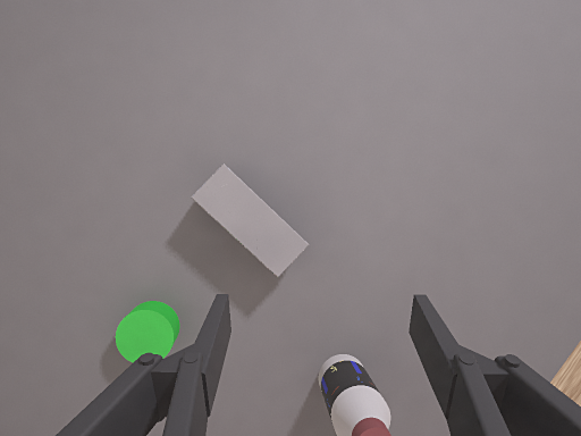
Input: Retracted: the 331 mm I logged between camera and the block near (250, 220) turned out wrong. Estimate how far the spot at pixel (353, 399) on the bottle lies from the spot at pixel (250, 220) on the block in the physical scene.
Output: 175 mm.
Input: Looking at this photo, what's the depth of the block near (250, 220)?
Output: 336 mm.
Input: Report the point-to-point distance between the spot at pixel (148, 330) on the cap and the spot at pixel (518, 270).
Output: 385 mm.
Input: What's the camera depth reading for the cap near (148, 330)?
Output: 344 mm.
